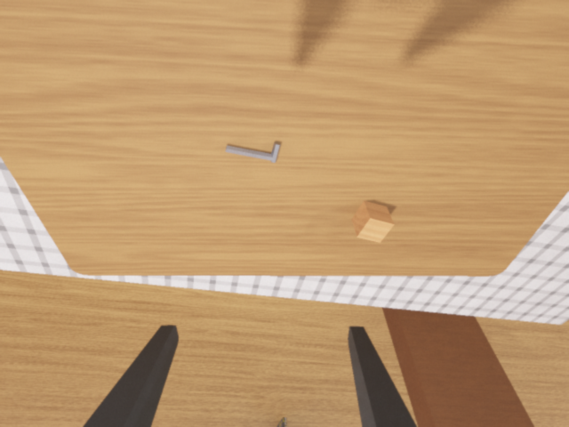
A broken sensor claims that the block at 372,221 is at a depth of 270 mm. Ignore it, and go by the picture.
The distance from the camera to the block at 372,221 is 330 mm.
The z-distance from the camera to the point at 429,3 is 228 mm.
